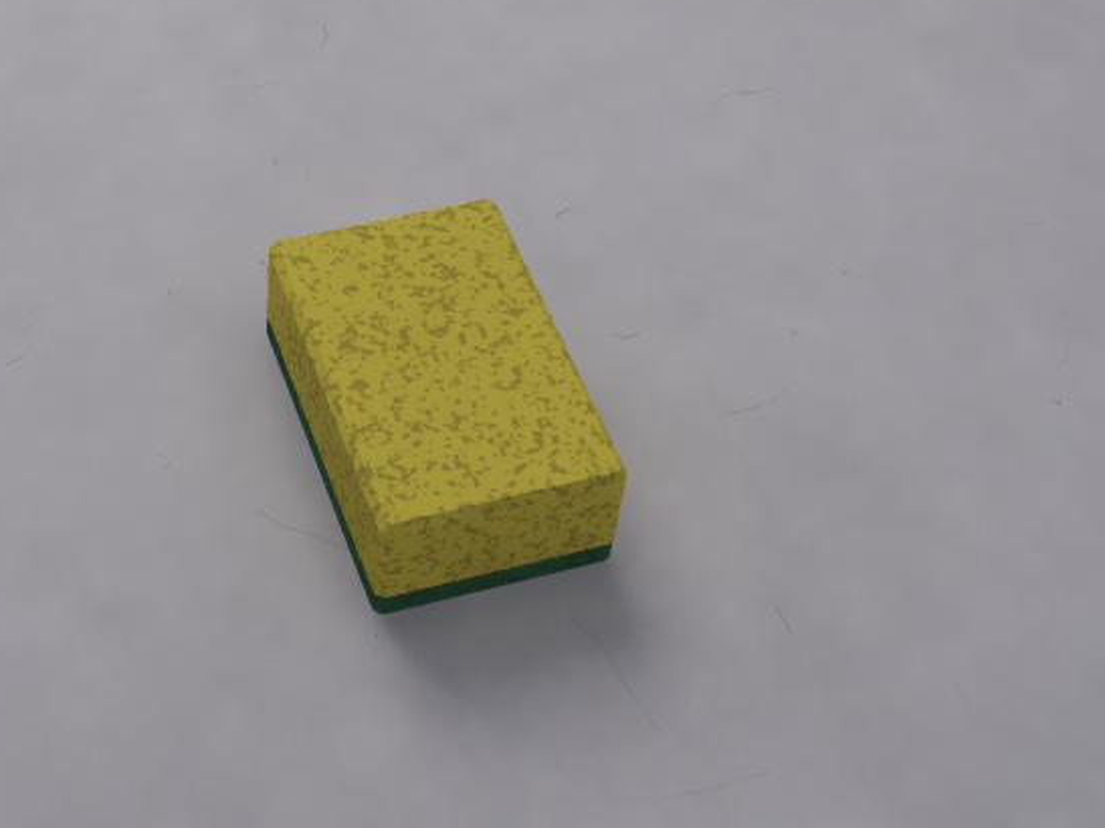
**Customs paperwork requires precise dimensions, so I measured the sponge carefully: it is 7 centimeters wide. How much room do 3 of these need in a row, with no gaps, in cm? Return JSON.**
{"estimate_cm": 21}

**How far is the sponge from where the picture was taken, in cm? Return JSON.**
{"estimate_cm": 58.4}

